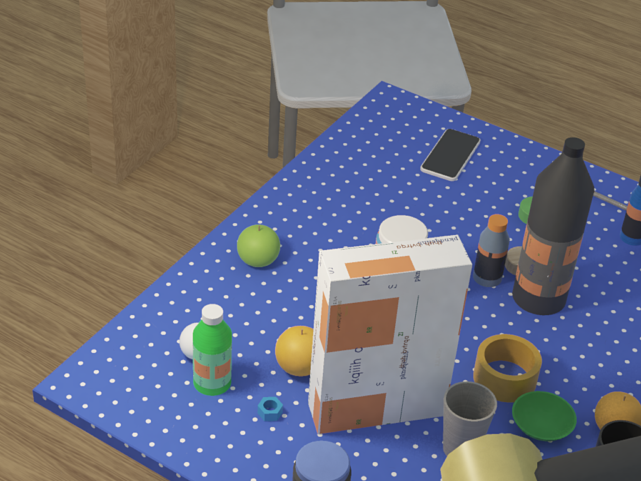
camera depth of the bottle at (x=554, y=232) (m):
1.95
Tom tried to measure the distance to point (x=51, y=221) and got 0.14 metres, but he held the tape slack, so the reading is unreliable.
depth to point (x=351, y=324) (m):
1.71
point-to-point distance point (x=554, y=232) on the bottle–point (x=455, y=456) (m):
0.68
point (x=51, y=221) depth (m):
3.18
